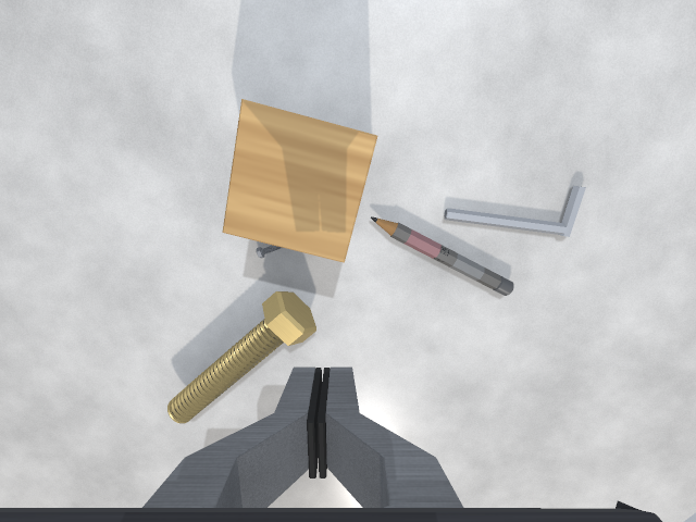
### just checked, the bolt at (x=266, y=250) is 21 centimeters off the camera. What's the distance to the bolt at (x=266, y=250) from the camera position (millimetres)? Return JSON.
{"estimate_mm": 210}

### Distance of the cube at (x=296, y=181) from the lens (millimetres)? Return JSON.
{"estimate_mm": 146}

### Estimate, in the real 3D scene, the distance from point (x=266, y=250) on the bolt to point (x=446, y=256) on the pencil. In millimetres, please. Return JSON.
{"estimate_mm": 107}

